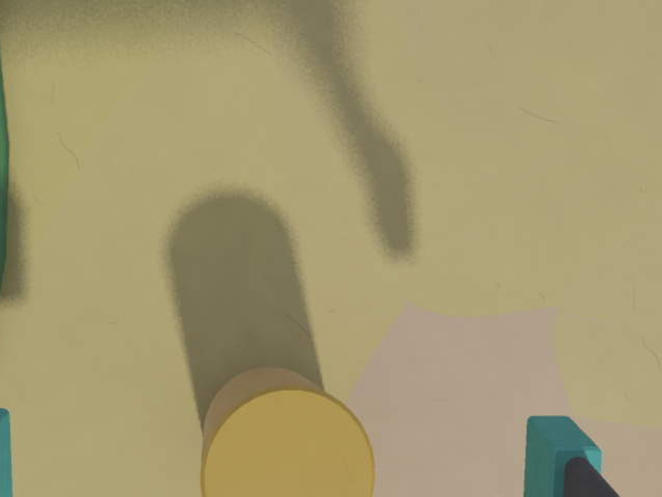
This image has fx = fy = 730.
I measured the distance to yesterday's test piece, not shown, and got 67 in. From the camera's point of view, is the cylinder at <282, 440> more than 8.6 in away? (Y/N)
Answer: N.
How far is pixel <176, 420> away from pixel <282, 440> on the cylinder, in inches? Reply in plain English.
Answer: Somewhere around 2.3 in.
